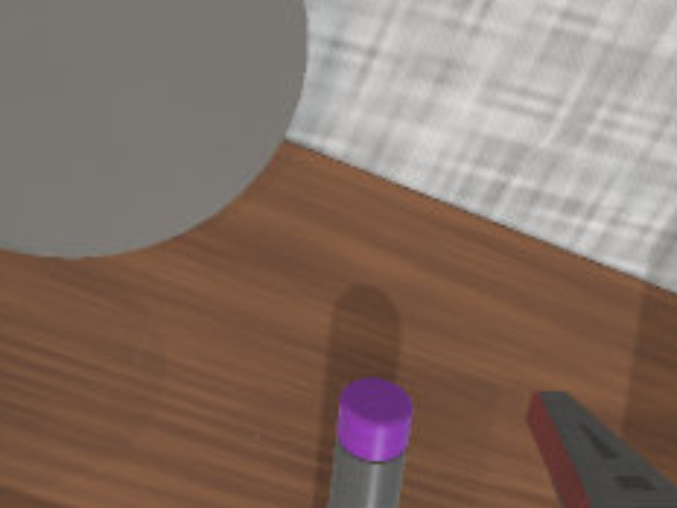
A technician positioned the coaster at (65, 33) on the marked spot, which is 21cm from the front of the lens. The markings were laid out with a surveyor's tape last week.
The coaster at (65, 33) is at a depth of 21cm.
